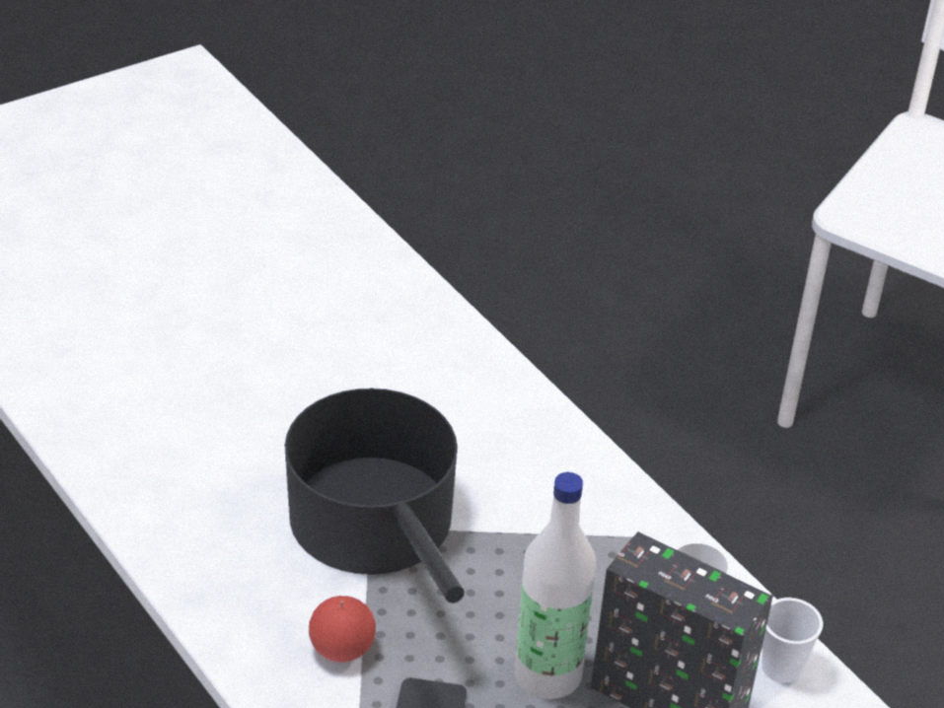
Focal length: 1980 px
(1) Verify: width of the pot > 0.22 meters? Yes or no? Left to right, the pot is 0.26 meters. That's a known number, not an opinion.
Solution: yes
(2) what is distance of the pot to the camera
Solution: roughly 3.33 meters
